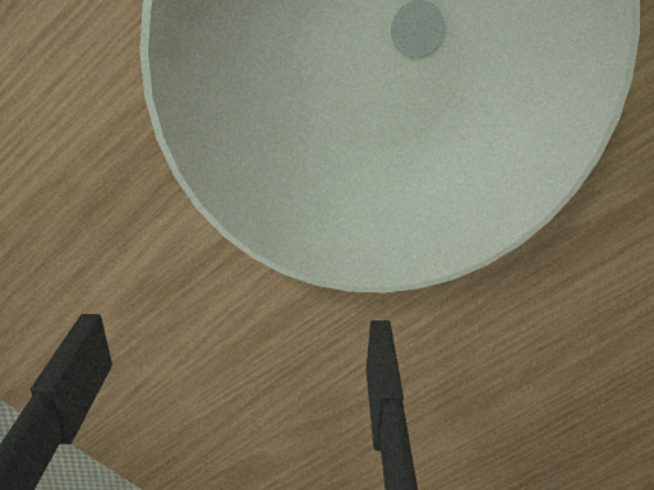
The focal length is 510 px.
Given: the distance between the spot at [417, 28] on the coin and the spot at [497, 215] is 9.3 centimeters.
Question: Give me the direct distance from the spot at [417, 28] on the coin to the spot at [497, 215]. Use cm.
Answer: 9.3 centimeters

